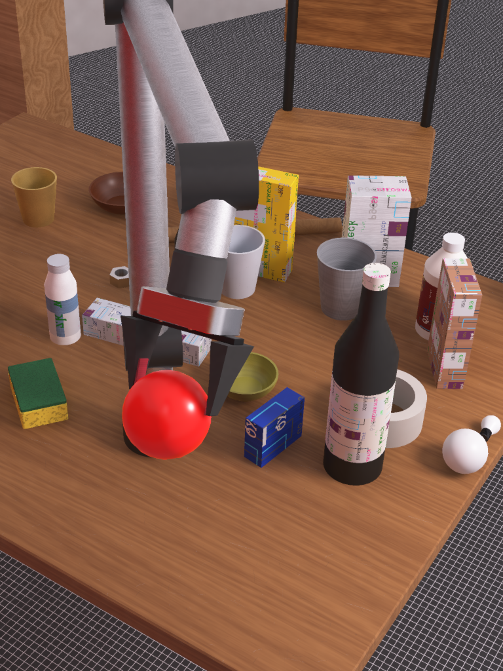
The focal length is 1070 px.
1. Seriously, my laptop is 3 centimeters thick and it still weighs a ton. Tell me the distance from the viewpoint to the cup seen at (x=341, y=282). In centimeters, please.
155.5
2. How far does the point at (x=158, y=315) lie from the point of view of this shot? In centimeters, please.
97
